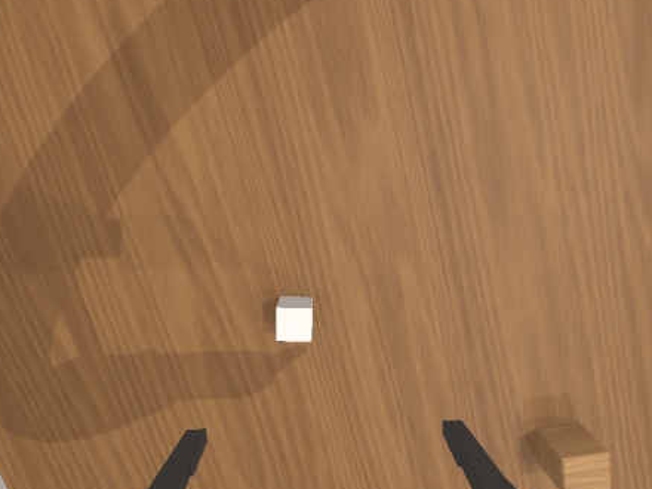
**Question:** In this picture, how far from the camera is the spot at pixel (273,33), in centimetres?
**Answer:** ~25.5 cm.

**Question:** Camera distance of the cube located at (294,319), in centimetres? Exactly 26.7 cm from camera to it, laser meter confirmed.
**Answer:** 26.7 cm.

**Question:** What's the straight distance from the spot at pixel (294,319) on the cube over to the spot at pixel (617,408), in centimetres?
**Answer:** ~26.9 cm.

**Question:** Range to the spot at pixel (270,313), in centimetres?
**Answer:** ~29.2 cm.

